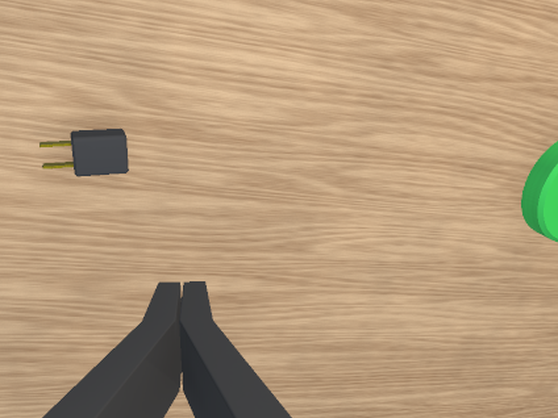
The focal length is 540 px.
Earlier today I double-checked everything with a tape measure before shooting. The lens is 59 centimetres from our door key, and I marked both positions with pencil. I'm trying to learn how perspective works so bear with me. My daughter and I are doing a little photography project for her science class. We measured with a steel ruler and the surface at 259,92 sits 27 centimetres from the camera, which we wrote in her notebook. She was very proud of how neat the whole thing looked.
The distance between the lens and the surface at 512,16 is 30.5 centimetres.
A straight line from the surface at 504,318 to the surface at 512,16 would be 20.7 centimetres long.
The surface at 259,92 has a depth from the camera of 27 centimetres.
